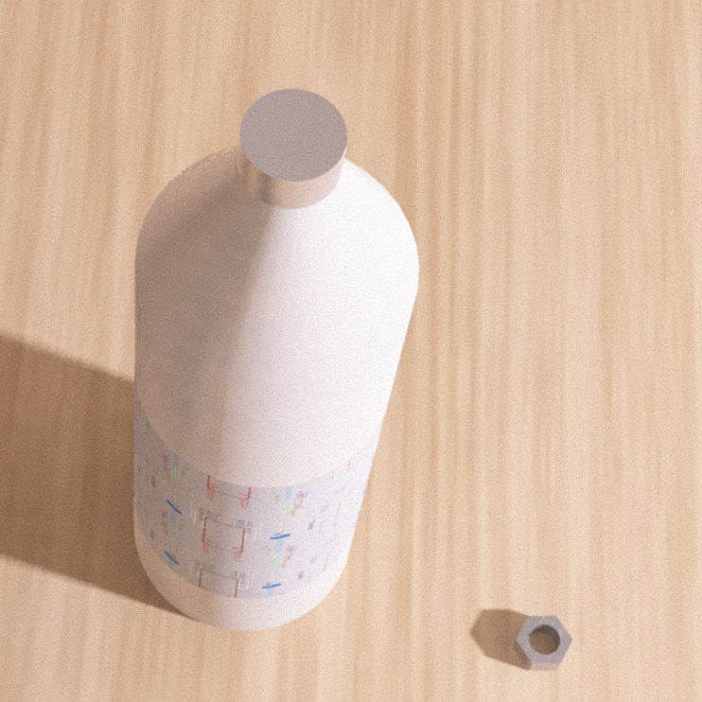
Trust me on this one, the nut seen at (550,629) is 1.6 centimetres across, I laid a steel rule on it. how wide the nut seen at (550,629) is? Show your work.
Real size = 1.6 cm (your figure)
There's nothing to calculate: the width is 1.6 cm.
